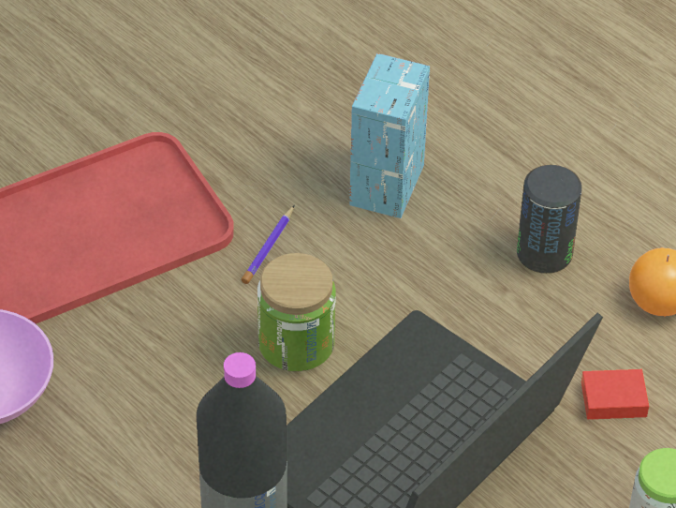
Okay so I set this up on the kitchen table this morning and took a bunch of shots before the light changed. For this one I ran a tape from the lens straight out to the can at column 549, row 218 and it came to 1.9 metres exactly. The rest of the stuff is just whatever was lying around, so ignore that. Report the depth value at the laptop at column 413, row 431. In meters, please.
About 1.8 metres.
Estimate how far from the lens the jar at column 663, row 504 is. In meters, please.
About 1.7 metres.
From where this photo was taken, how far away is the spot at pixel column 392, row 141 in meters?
About 1.9 metres.
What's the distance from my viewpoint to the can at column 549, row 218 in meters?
1.9 metres.
